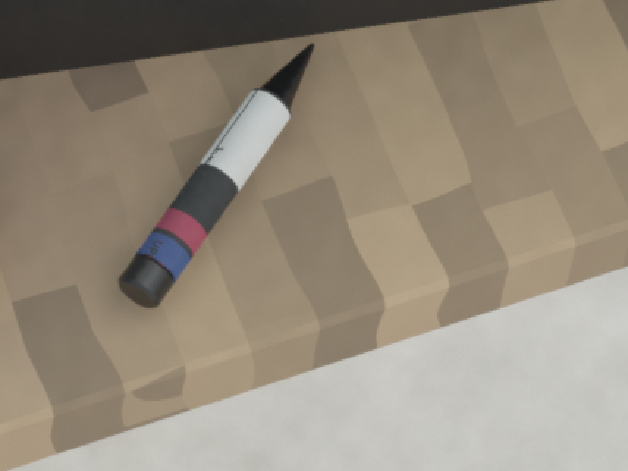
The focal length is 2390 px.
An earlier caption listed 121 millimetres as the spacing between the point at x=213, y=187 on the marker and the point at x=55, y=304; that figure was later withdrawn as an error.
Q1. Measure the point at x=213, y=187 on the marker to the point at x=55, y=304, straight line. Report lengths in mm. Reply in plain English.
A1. A straight line from the point at x=213, y=187 on the marker to the point at x=55, y=304 would be 53 millimetres long.

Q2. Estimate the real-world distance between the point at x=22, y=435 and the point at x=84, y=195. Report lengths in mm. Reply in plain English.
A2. The Euclidean distance from the point at x=22, y=435 to the point at x=84, y=195 measures 70 millimetres.

